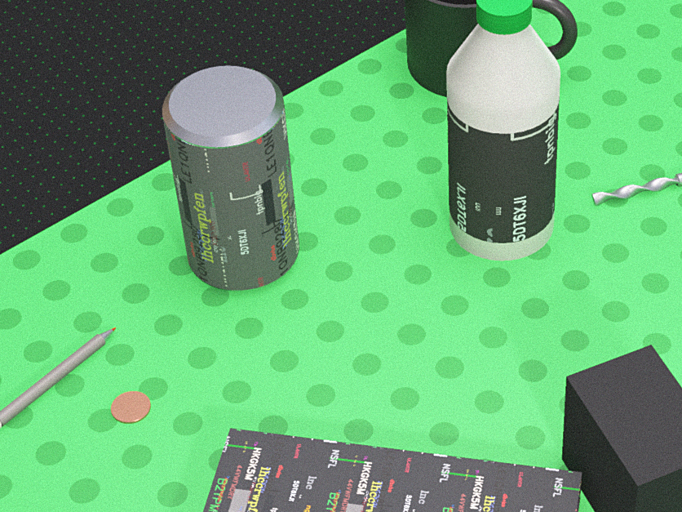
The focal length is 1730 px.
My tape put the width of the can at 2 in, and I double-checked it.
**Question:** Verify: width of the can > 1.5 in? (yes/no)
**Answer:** yes

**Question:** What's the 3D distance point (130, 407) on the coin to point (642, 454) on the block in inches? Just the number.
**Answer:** 9

